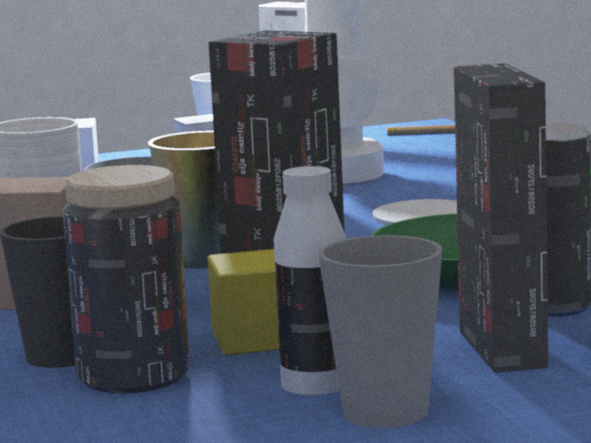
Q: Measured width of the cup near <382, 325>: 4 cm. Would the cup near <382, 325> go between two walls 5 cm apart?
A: Yes.
